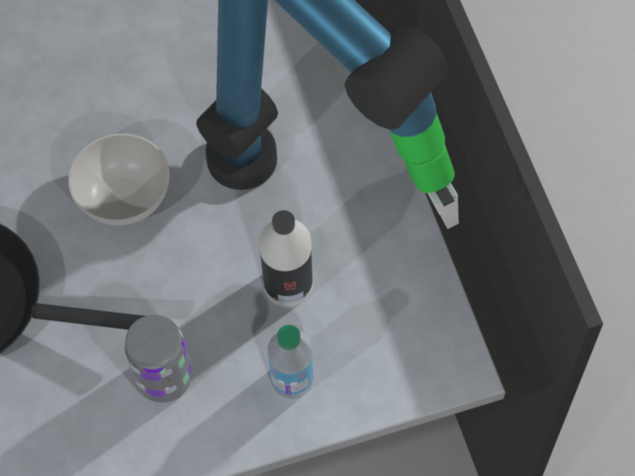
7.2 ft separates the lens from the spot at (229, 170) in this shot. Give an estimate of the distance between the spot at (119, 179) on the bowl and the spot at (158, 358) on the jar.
1.3 ft
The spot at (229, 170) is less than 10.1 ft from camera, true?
yes
